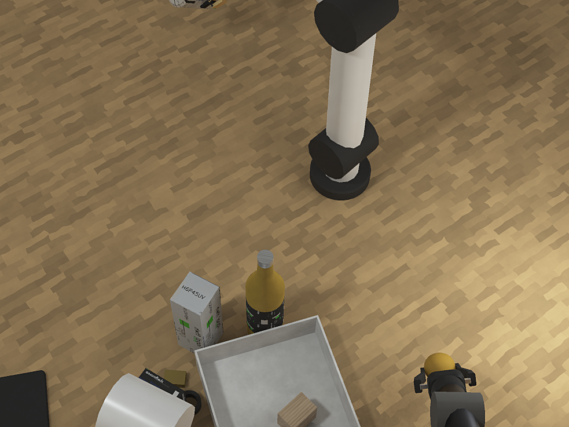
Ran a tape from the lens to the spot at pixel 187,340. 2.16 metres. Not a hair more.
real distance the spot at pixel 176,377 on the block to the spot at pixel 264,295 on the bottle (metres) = 0.32
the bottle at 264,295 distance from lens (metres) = 2.03
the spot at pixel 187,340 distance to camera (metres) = 2.16
